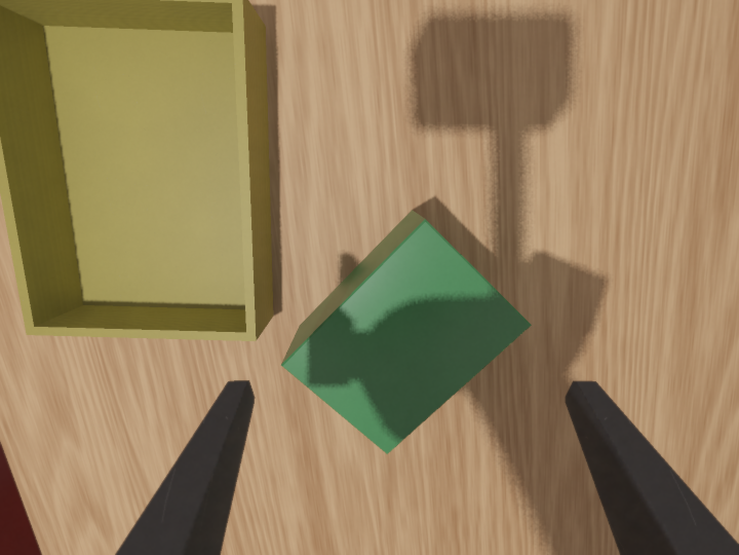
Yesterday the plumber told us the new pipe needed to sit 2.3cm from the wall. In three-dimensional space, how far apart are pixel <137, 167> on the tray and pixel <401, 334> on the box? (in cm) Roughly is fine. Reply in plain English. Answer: As the crow flies, pixel <137, 167> on the tray to pixel <401, 334> on the box is 17cm.
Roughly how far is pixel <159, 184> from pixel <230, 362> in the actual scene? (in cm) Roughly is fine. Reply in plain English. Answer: Between pixel <159, 184> and pixel <230, 362>, the distance is 11cm.
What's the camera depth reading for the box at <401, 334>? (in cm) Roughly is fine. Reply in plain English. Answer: The distance from the camera to the box at <401, 334> is 18cm.
